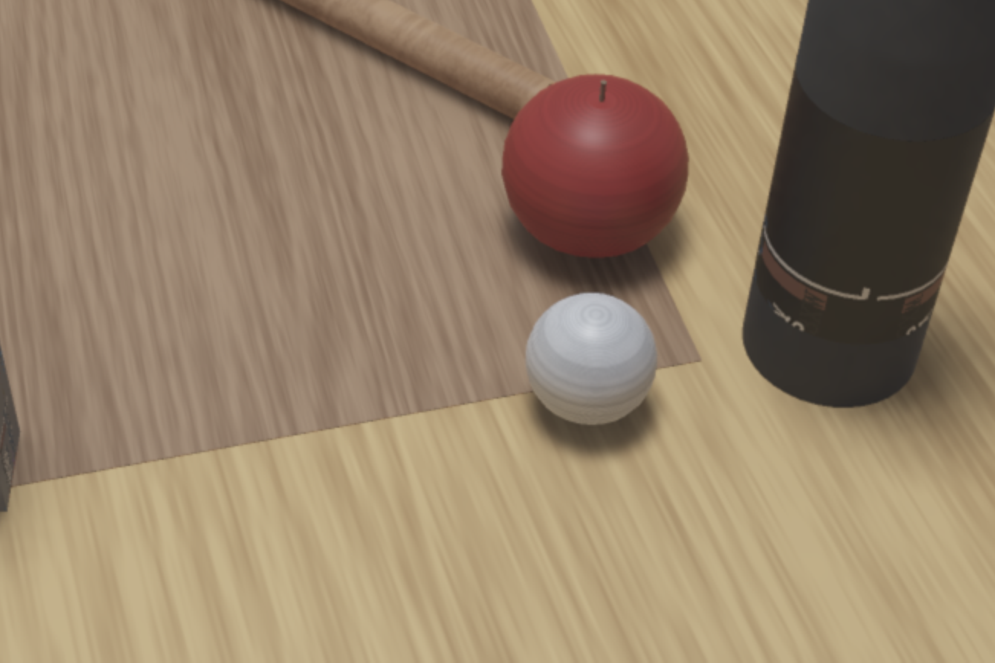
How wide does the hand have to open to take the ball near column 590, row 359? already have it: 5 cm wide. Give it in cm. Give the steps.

True size ≈ 5.0 cm (given)
Answer: 5.0 cm
